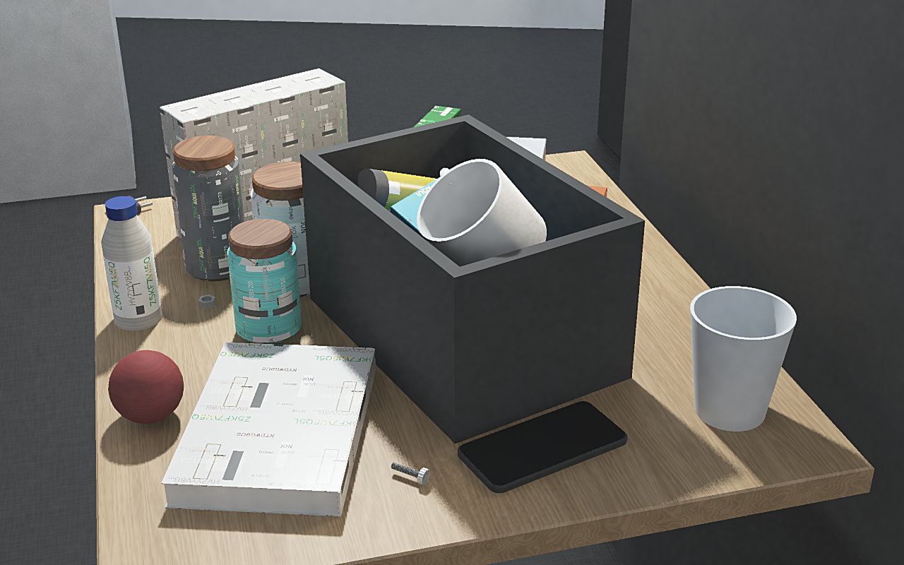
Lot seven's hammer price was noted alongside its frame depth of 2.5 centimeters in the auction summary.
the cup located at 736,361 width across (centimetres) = 7.8
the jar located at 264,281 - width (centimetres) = 6.5
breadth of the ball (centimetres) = 6.5
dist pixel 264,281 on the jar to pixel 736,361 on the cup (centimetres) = 45.5
